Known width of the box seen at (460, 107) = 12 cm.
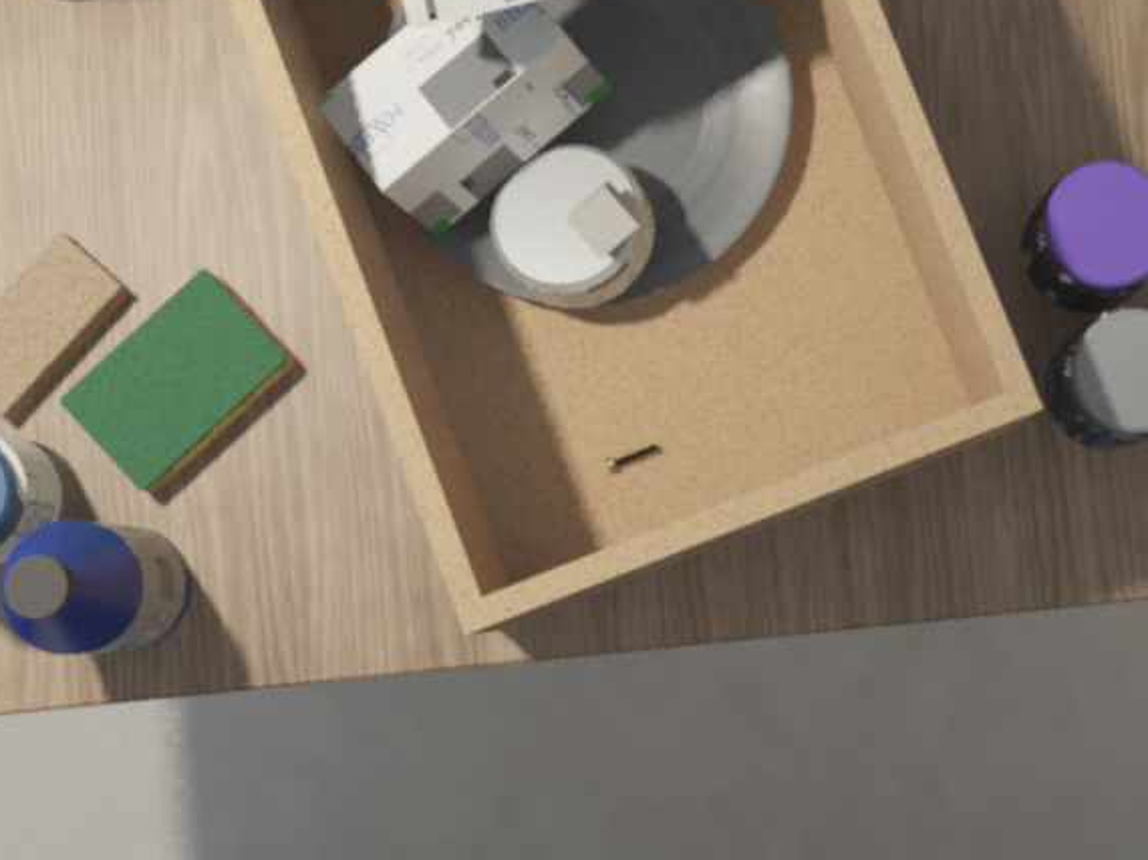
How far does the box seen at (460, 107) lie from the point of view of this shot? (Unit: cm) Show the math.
Actual size ≈ 12.0 cm (your figure)
Opposite edges: (370, 174), (553, 19)
Apparent size = √((553 - 370)² + (174 - 19)²) = 240 px
Focal length ≈ 2510 px
Distance from the camera = focal length · actual size / apparent size = 2510 · 12.0 / 240 = 125.5 cm
